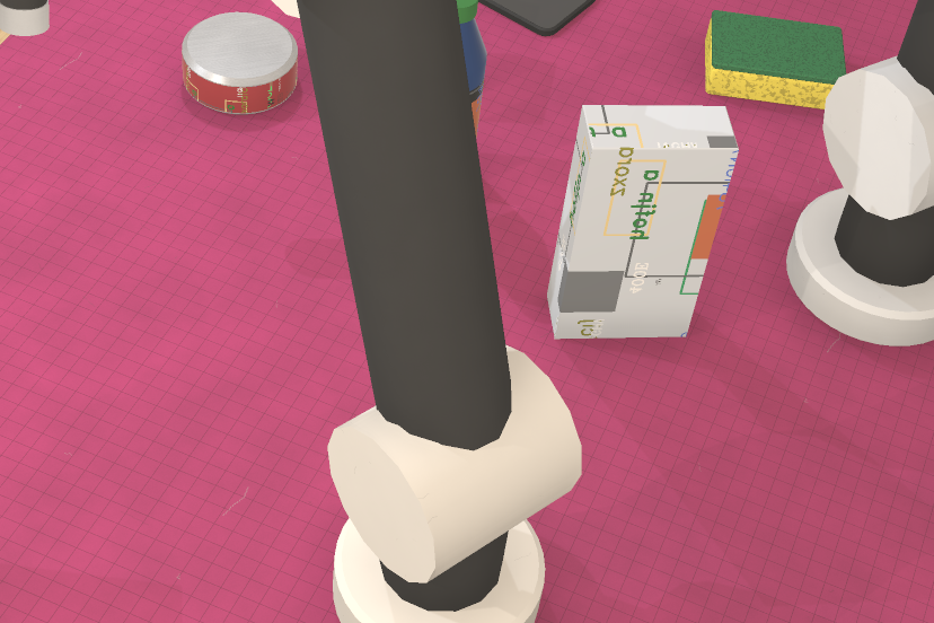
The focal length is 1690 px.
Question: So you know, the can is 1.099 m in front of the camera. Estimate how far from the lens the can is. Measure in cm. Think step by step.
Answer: Depth = 109.9 cm (as stated)
No estimate is needed, so the answer is 109.9 cm.
